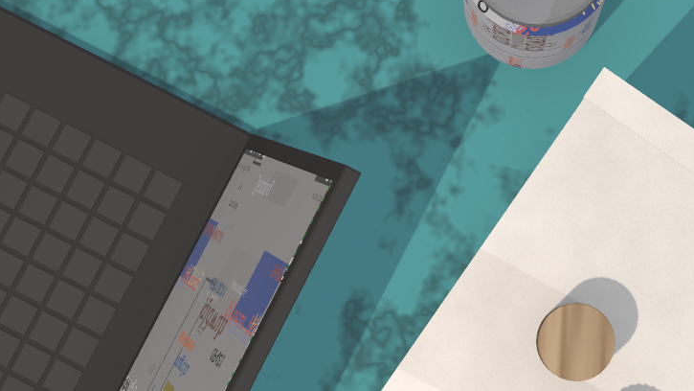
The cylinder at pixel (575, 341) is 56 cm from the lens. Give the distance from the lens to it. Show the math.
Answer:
Depth ≈ 56.0 cm (from the question)
There's nothing to calculate: the depth is 56.0 cm.
